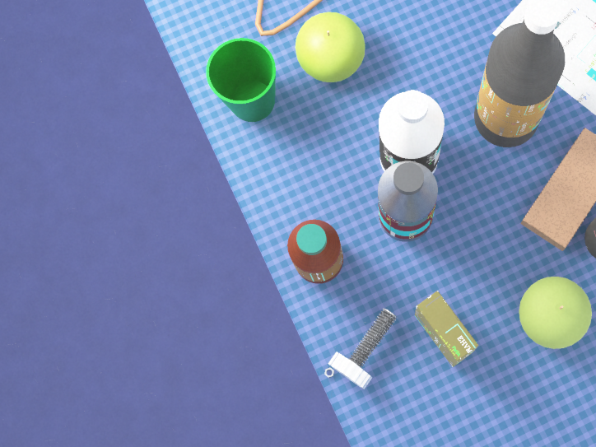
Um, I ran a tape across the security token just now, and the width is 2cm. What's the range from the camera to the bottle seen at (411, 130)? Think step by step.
Actual size ~ 6.5 cm
Edge pixels: (379, 129), (442, 133)
Size in the image = sqrt((442 - 379)**2 + (133 - 129)**2) = 63 px
Focal length ~ 1050 px
Distance from the camera = focal length * actual size / size in the image = 1050 * 6.5 / 63 = 108.3 cm
